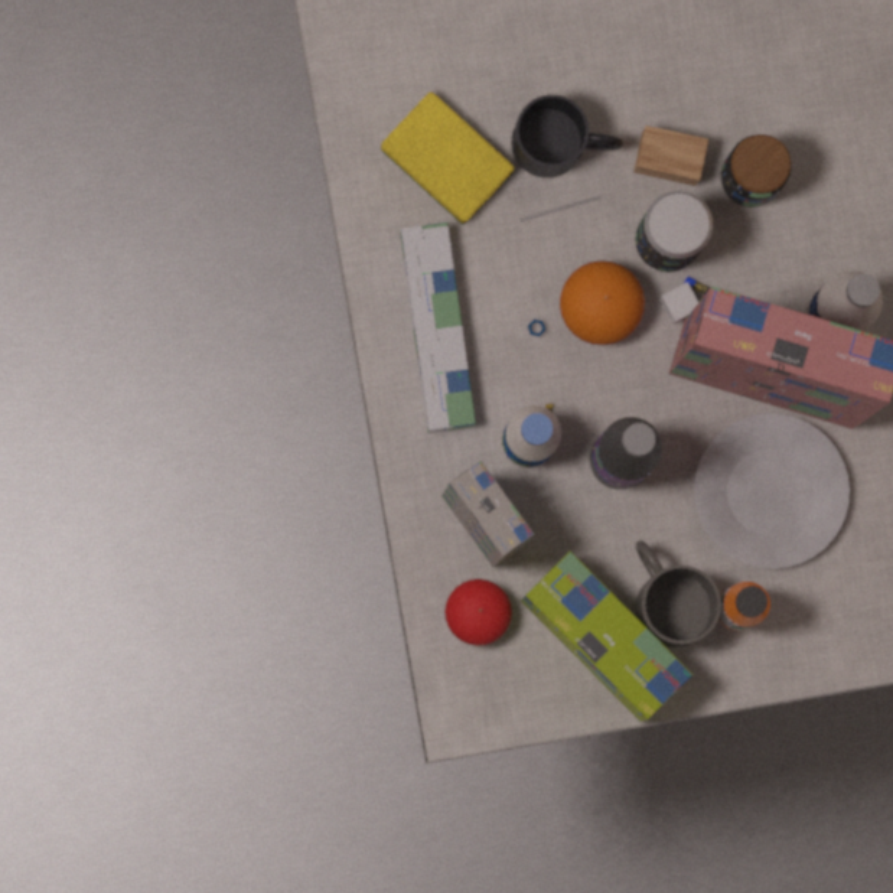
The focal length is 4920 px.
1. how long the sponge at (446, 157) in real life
0.11 m
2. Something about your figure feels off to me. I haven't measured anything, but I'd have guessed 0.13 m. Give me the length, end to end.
0.11 m
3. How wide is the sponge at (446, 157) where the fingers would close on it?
0.08 m
